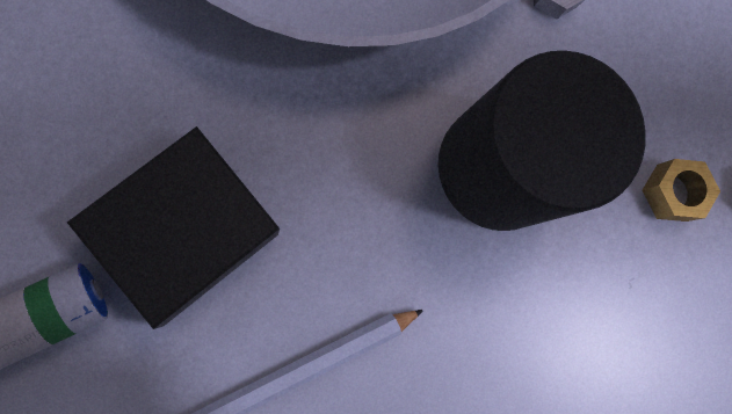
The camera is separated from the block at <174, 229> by 7.1 inches.
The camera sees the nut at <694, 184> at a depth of 9 inches.
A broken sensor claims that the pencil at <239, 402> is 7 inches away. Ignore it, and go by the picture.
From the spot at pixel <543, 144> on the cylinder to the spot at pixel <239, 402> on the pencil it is 4.5 inches.
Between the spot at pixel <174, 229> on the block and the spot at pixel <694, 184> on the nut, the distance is 6.8 inches.
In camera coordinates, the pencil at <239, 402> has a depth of 7.6 inches.
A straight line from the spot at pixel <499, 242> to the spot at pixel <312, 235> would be 2.5 inches long.
